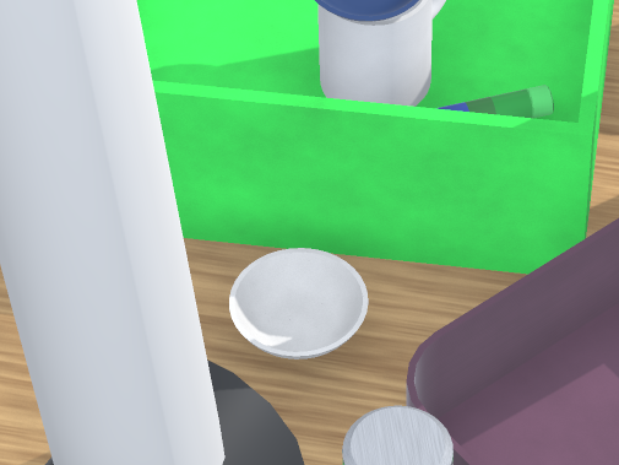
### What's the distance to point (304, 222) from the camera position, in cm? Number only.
155

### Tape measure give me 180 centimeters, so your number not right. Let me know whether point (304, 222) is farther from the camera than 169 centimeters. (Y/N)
Y

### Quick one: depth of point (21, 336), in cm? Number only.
130

